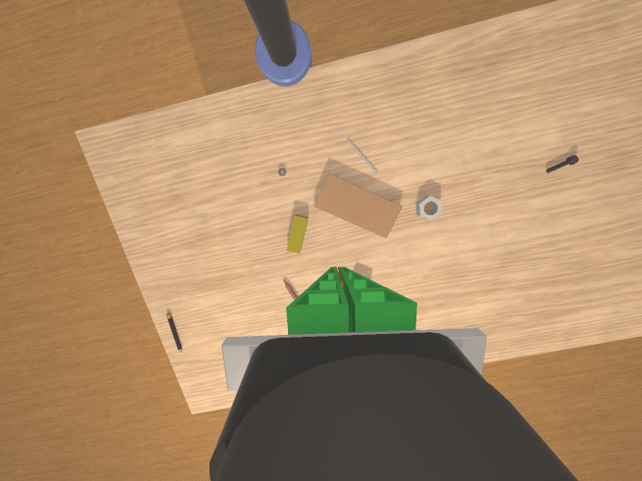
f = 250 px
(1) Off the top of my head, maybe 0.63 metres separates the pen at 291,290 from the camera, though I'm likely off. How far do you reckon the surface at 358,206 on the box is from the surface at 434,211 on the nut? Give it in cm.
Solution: Around 14.1 centimeters.
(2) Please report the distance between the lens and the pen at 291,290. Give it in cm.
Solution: Roughly 49.9 centimeters from the viewpoint.
